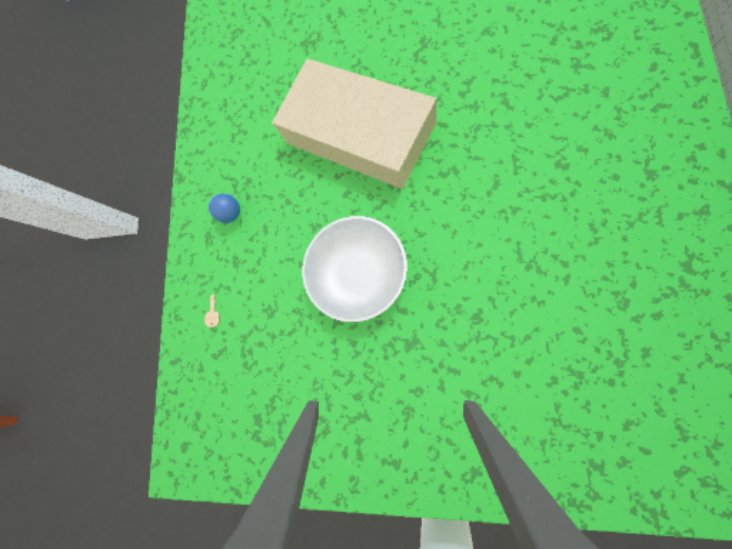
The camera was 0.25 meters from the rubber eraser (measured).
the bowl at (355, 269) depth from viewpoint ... 0.432 meters.
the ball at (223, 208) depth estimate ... 0.451 meters.
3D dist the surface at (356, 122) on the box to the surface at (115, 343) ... 1.744 meters.
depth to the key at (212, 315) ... 0.466 meters.
